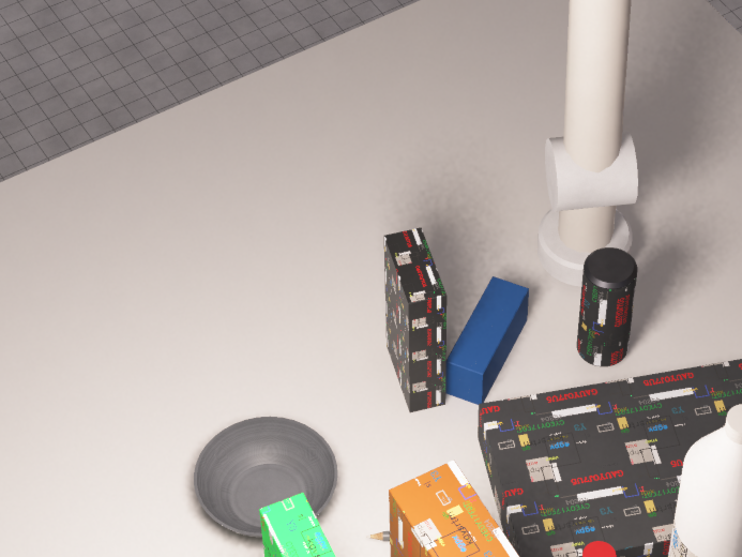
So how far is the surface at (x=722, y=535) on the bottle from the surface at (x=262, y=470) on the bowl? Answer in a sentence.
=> My estimate is 0.5 meters.
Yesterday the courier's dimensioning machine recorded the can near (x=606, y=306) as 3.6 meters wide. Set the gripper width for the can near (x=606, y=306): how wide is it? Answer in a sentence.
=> I think there's been a mix-up: it looks like 0.05 meters, not 3.6 meters.
